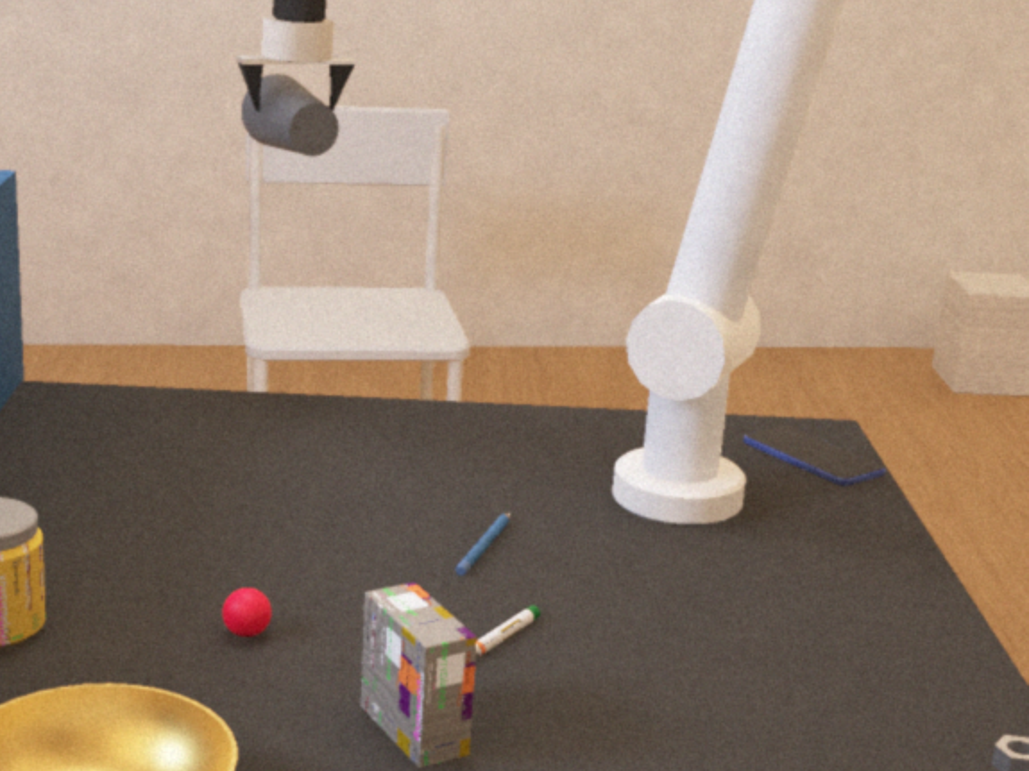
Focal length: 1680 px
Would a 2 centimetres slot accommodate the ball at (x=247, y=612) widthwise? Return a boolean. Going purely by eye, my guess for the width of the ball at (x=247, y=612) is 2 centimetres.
False.
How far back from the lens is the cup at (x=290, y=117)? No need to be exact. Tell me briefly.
I'd say 173 centimetres.
